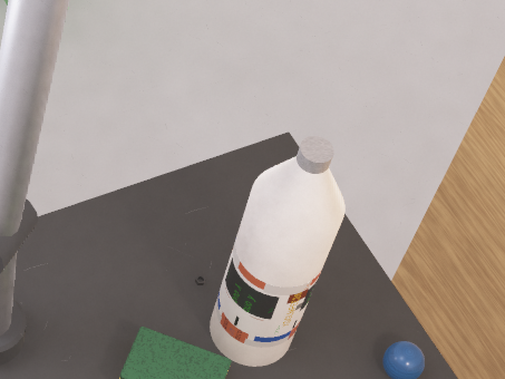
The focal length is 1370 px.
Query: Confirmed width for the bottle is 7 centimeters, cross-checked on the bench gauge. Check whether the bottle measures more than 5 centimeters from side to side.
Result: yes
